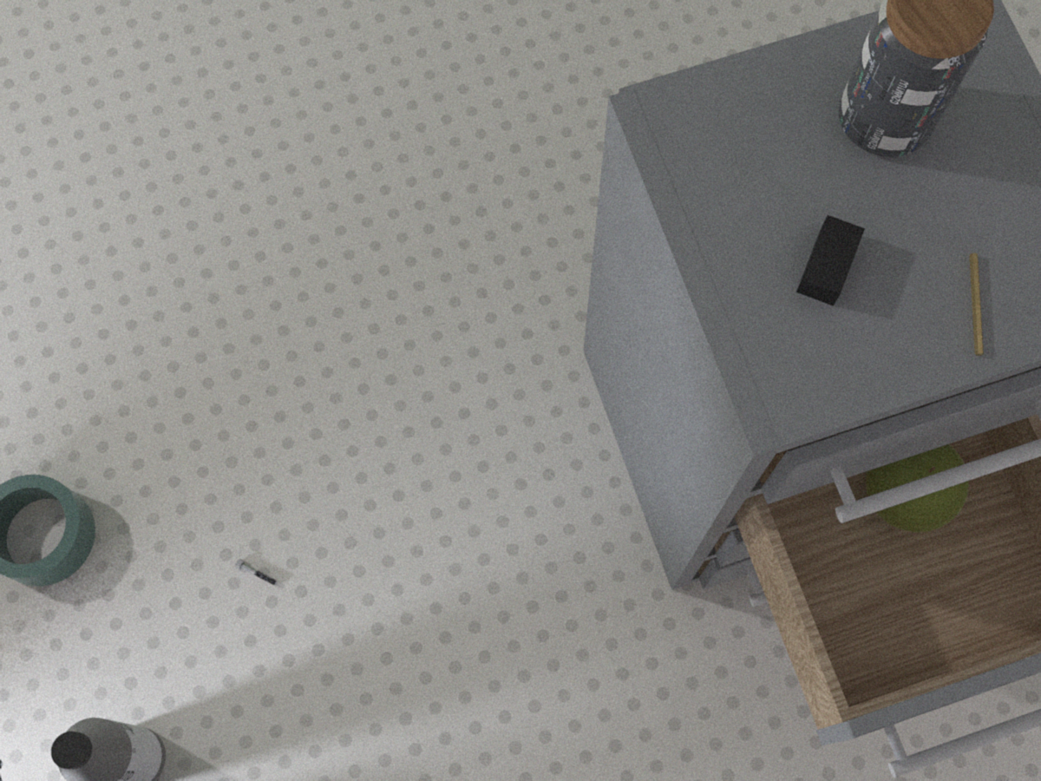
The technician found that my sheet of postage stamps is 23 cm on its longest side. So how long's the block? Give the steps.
Distance from the camera ≈ 81.2 cm
Endpoints: (816, 298), (845, 221)
Span in pixels = √((845 − 816)² + (298 − 221)²) = 82 px
Focal length ≈ 1290 px
Actual span = distance from the camera × span in pixels / focal length = 81.2 × 82 / 1290 = 5.2 cm
